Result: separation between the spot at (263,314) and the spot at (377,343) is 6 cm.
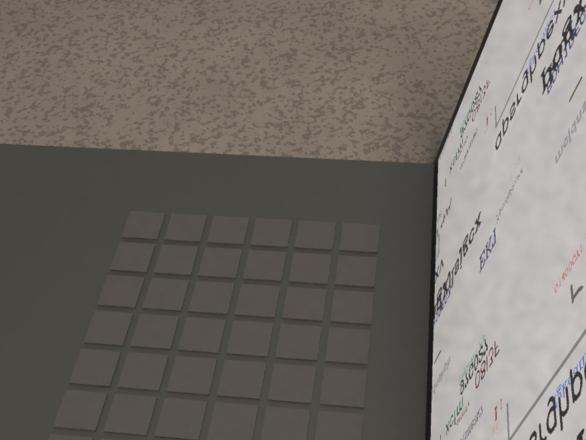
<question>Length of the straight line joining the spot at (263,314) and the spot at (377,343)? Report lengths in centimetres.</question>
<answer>6</answer>
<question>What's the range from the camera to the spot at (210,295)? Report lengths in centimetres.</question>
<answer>47</answer>
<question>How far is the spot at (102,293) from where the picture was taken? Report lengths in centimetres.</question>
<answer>48</answer>
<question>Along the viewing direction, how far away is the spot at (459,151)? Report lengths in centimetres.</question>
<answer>47</answer>
